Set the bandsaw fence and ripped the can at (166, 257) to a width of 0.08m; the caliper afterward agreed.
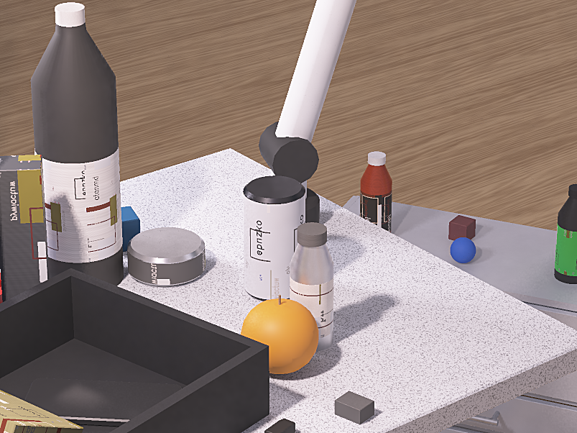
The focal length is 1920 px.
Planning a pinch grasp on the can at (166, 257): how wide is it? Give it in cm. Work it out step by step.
Real span ≈ 8.0 cm (your figure)
No estimate is needed, so the answer is 8.0 cm.
